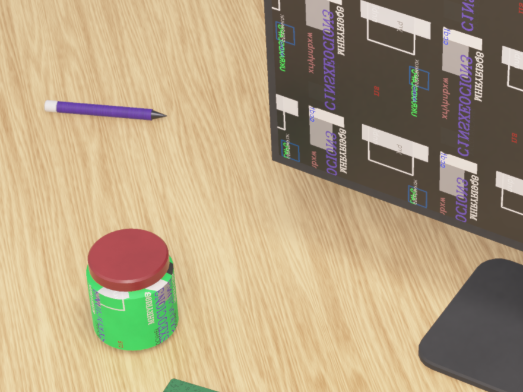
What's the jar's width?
0.08 m

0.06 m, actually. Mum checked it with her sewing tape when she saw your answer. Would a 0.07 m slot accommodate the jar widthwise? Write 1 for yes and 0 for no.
1

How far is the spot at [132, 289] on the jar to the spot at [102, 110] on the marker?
0.27 m

